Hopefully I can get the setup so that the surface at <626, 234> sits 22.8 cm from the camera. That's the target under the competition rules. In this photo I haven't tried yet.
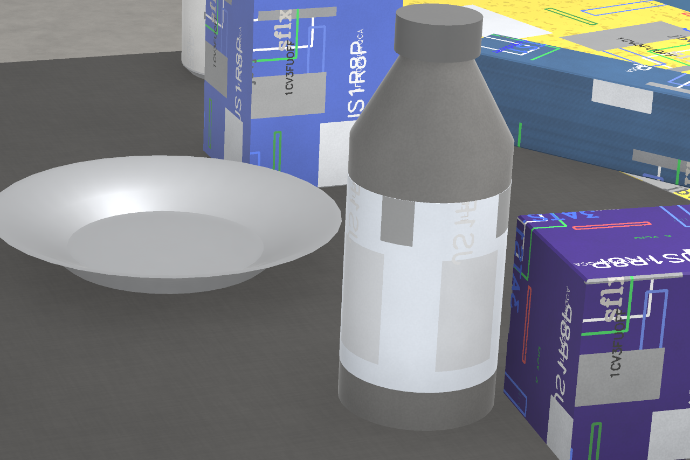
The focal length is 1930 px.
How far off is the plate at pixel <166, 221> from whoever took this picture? 86 cm
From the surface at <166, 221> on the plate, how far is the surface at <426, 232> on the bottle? 22.9 cm
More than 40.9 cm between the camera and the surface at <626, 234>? yes
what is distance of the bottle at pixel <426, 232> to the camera 65.8 cm
